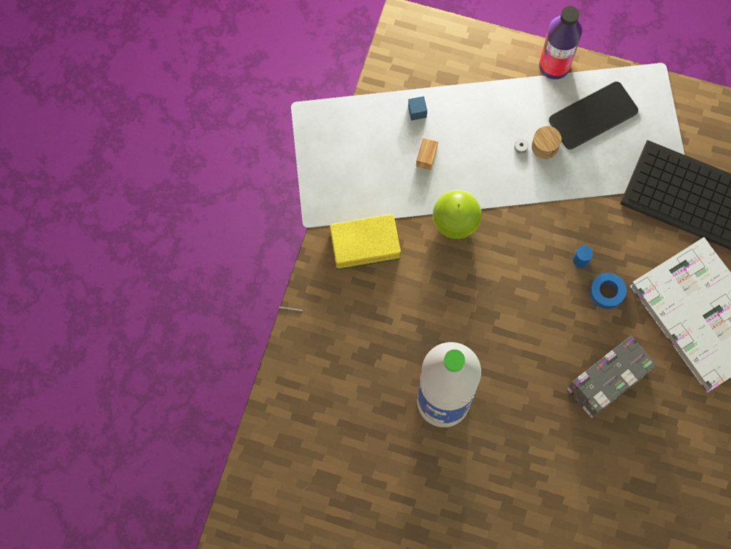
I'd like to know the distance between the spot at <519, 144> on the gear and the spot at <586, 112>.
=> 0.14 m
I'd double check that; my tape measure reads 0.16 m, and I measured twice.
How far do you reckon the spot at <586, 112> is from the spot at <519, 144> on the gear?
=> 0.16 m
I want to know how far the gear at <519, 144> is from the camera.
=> 2.36 m
